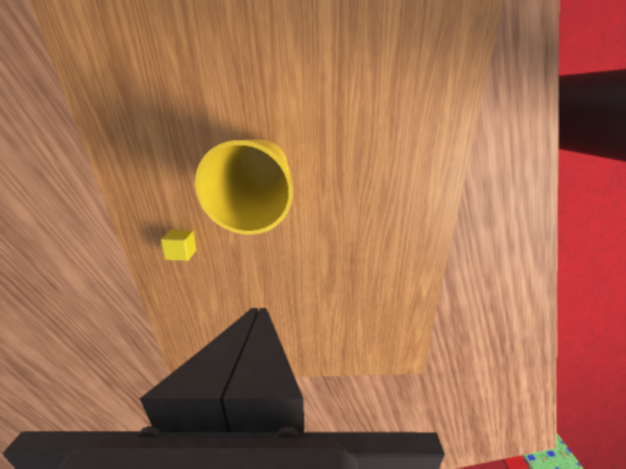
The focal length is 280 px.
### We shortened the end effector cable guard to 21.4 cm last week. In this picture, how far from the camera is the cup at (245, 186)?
approximately 26.9 cm

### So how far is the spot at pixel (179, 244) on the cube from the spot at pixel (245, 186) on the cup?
approximately 9.6 cm

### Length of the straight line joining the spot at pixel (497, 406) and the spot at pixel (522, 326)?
approximately 17.4 cm

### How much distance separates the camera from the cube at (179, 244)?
approximately 28.8 cm

